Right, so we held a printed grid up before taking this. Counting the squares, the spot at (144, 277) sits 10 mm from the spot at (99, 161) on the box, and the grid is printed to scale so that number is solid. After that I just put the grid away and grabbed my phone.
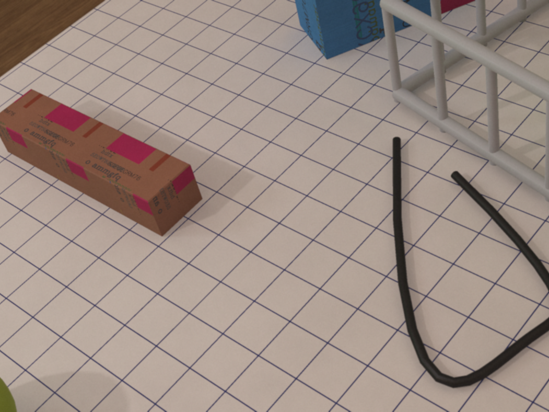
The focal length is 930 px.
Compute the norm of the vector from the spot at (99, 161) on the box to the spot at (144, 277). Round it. Roughly 10 cm. The 10 mm figure must have the wrong number or unit.
